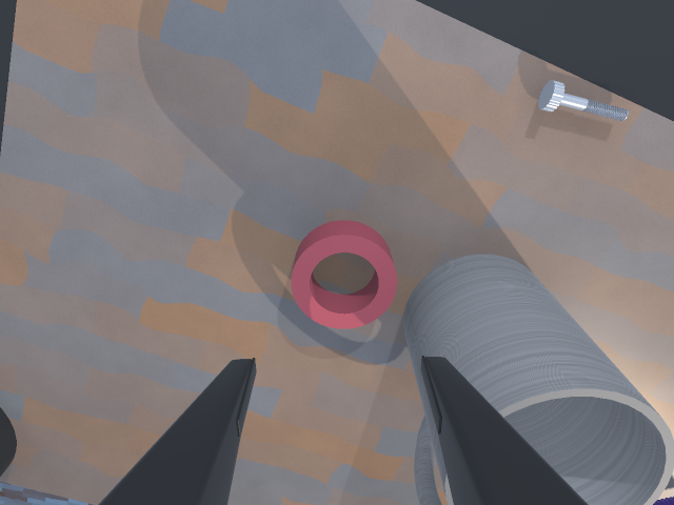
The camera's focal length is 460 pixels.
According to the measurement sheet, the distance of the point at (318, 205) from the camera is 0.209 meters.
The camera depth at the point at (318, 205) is 0.209 meters.
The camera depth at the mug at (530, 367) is 0.143 meters.
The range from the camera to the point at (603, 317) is 0.234 meters.
